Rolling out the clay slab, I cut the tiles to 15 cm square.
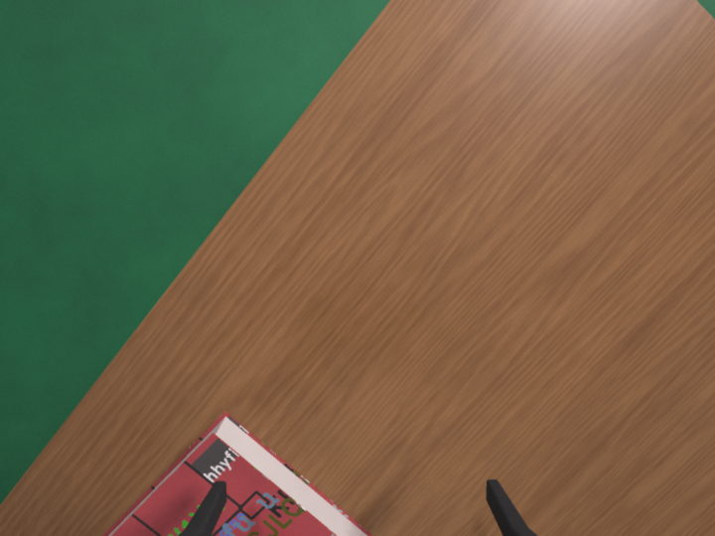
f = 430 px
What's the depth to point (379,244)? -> Roughly 20.4 cm.
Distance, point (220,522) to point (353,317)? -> ~11.6 cm
